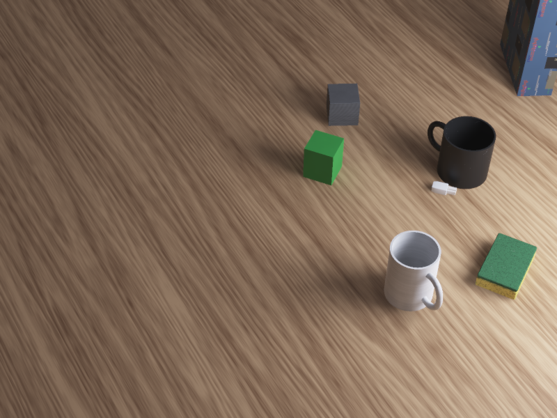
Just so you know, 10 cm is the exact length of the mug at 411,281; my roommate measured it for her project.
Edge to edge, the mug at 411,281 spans 6 cm.
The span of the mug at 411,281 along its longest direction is 10 cm.
